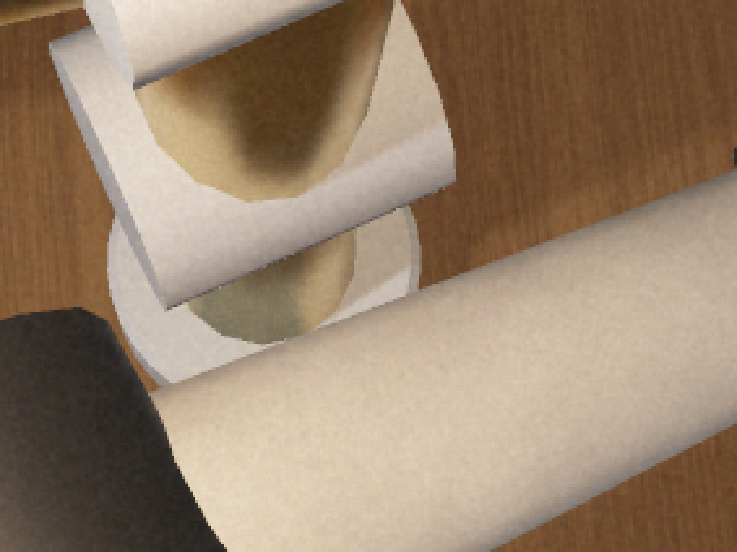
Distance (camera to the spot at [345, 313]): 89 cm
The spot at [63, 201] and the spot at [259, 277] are 17.4 cm apart.
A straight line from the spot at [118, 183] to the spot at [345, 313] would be 21.7 cm long.
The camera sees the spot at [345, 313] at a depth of 89 cm.
